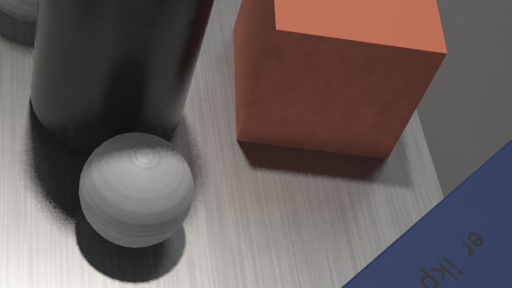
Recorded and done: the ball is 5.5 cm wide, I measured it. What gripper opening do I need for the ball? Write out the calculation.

True span: about 5.5 cm, as given
No estimate is needed, so the answer is 5.5 cm.
